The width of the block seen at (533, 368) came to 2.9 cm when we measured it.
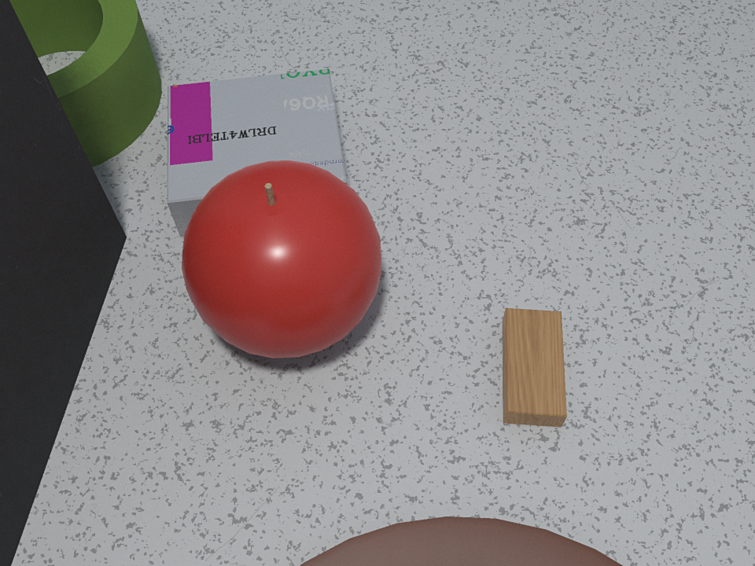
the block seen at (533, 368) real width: 2.9 cm
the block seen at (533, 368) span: 5.7 cm
